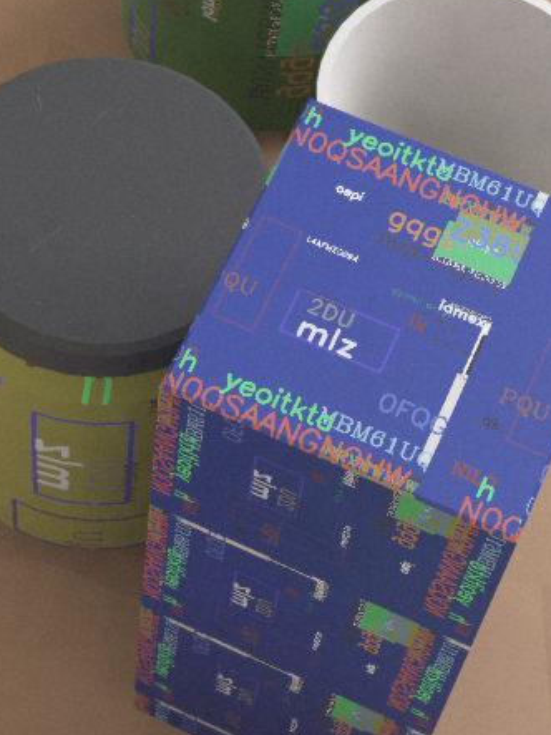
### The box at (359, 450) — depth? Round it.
Around 17 in.

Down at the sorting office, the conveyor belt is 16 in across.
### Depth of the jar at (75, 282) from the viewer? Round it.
Around 21 in.

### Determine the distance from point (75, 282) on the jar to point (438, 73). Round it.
About 6 in apart.

